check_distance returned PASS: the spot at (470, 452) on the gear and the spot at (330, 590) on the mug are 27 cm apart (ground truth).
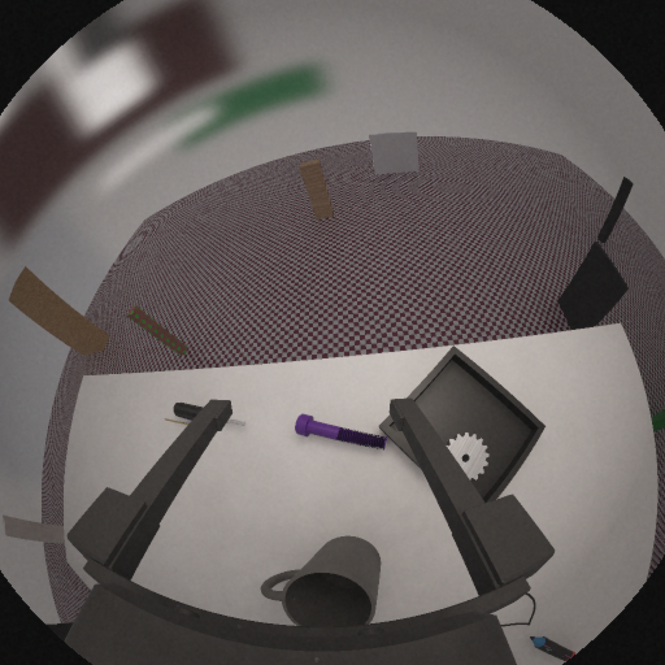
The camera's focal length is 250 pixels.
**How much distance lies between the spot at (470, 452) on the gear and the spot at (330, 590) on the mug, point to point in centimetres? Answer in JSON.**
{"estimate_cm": 27}

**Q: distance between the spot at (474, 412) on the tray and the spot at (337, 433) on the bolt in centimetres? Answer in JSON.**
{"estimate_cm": 20.6}

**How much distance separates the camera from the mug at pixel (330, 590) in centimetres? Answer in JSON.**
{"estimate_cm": 20}

